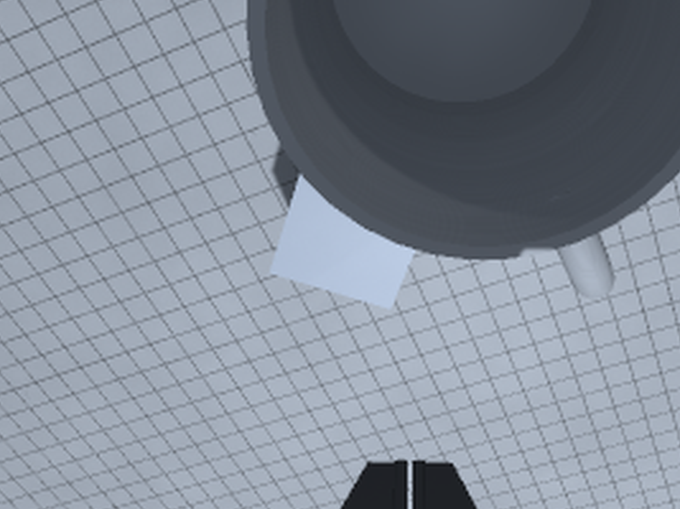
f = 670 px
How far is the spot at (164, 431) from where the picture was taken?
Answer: About 29.3cm from the camera.
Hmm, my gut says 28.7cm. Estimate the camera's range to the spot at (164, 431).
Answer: Depth: 29.3cm.
